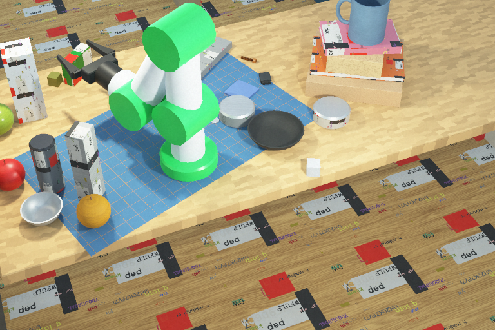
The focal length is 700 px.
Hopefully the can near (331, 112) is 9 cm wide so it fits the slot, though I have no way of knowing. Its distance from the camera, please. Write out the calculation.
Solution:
Real size: about 8.4 cm
Opposite edges: (312, 110), (349, 115)
Apparent size = sqrt((349 - 312)^2 + (115 - 110)^2) = 37 px
Distance = focal length * real size / apparent size = 700 * 8.4 / 37 = 158.9 cm
